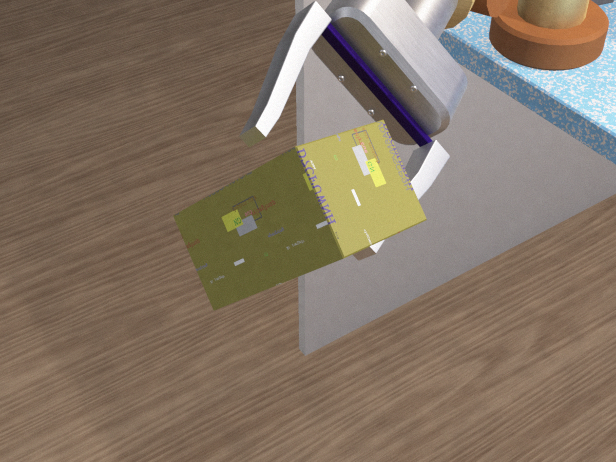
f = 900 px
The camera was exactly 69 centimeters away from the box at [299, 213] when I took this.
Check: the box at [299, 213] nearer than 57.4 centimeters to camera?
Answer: no
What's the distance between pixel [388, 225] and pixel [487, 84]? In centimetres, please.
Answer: 144.4
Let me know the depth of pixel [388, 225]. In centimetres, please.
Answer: 71.5
